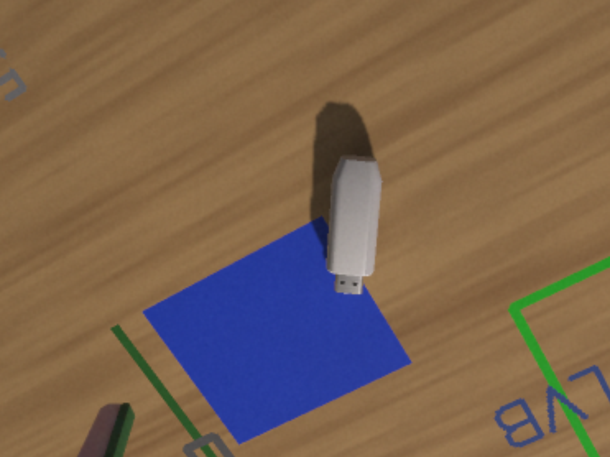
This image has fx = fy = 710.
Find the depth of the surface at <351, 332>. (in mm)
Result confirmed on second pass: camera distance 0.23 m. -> 230 millimetres
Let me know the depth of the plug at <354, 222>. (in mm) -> 209 millimetres
